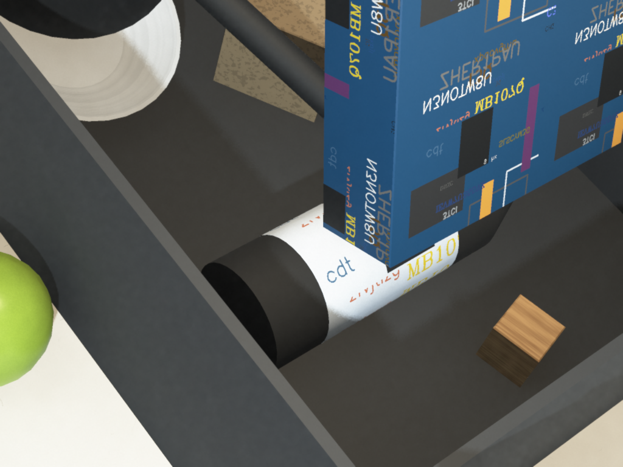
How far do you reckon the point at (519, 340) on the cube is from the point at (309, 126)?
roughly 22.6 cm
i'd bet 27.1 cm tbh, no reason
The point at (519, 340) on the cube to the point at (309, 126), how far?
roughly 22.6 cm
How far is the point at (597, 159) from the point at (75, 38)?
roughly 38.4 cm
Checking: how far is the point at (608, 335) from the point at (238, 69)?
roughly 31.7 cm
